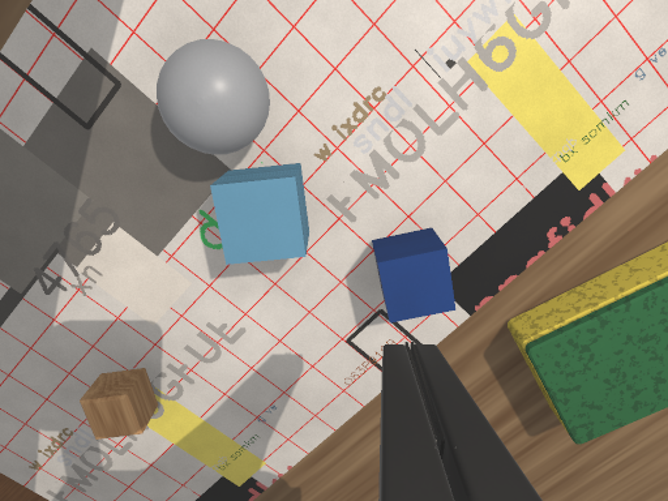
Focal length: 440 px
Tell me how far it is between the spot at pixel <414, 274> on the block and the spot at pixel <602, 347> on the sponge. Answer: 9.8 centimeters
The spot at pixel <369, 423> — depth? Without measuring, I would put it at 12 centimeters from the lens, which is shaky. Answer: 25.8 centimeters
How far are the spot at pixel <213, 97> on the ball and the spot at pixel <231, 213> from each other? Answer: 4.5 centimeters
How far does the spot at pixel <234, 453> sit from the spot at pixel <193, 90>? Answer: 20.9 centimeters
